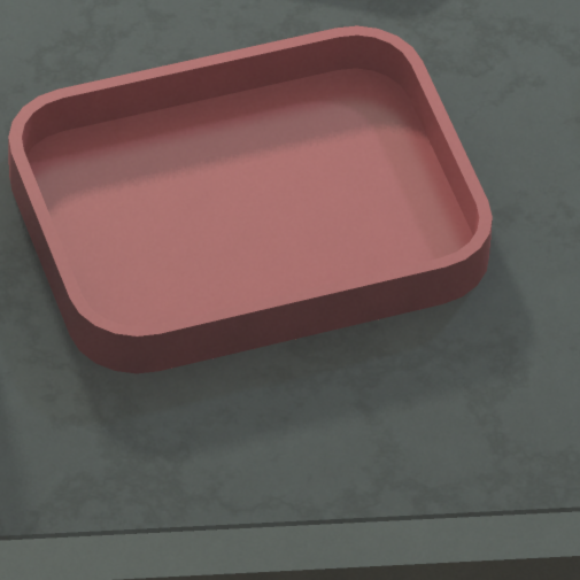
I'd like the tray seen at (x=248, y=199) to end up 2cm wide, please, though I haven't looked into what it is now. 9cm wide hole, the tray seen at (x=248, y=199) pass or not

No.

